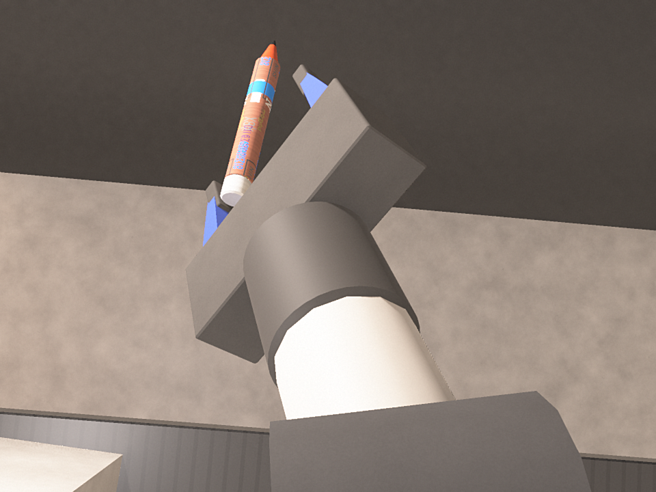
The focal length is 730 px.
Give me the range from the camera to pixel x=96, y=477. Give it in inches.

23.5 in

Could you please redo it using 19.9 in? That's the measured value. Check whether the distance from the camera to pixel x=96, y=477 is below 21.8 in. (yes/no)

yes

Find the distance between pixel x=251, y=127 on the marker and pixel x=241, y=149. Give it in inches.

0.5 in

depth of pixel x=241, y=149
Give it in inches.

12.8 in

